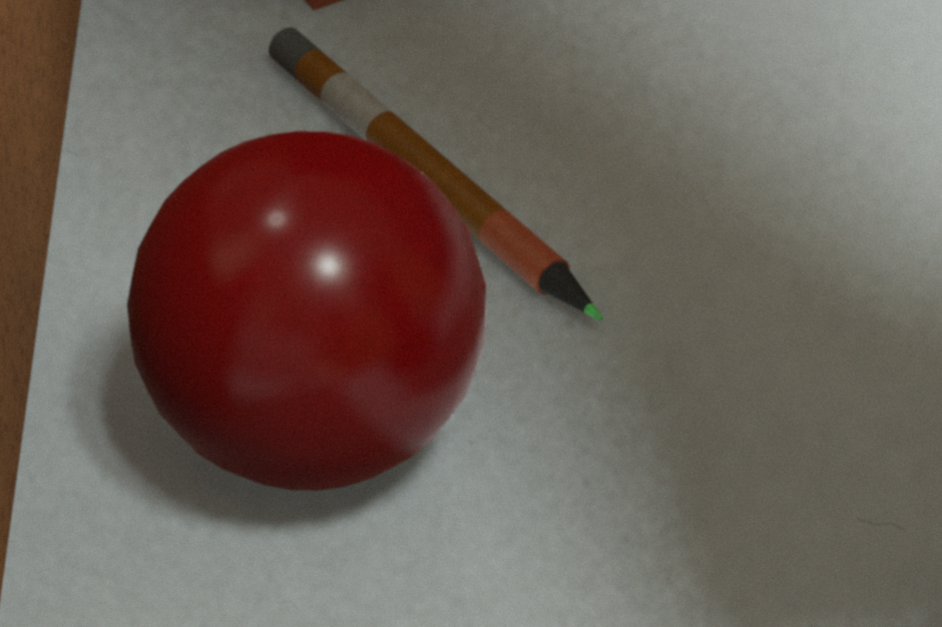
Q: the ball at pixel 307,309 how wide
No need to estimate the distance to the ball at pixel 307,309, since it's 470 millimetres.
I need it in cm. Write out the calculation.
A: Depth ~ 47.0 cm (as stated)
Edges: (127, 310), (485, 310)
Apparent span = 485 - 127 = 358 px
Focal length ~ 3500 px
True span = depth * apparent span / focal length = 47.0 * 358 / 3500 = 4.8 cm
